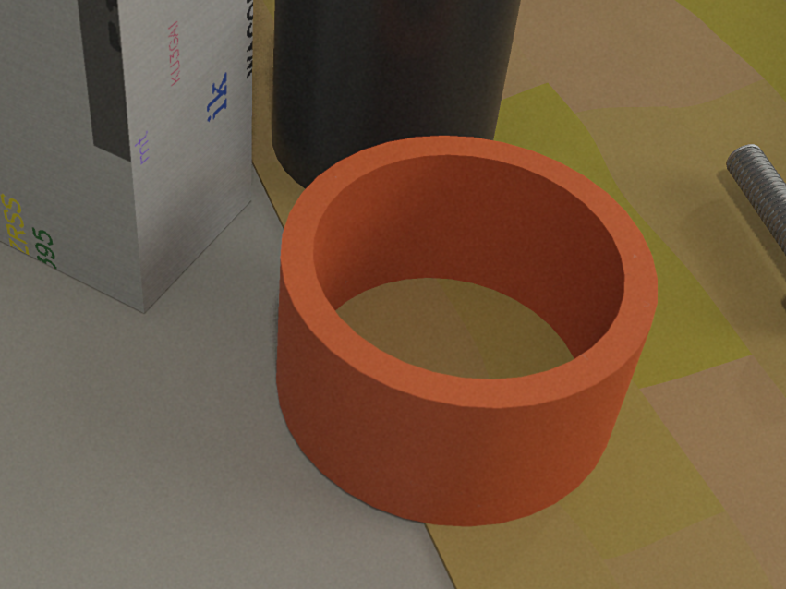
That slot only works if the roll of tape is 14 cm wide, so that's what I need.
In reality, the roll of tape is 8.7 cm wide.
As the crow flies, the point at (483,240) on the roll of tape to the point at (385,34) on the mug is 6.5 cm.
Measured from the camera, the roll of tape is 33.9 cm away.
